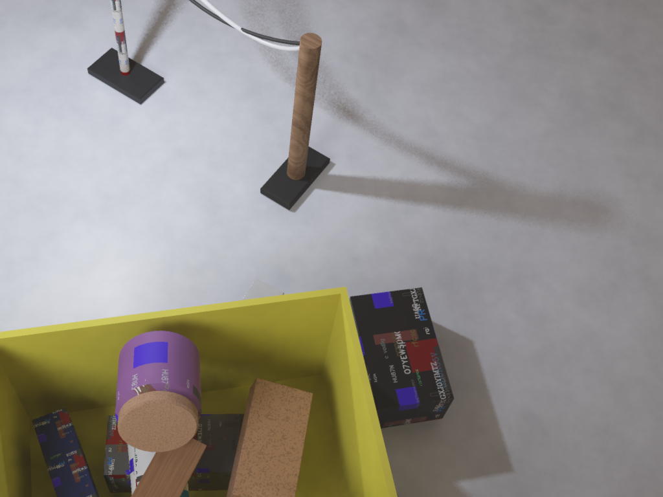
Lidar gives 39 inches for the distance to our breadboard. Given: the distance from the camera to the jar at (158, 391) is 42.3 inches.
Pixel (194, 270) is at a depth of 61 inches.
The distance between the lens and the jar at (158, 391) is 42.3 inches.
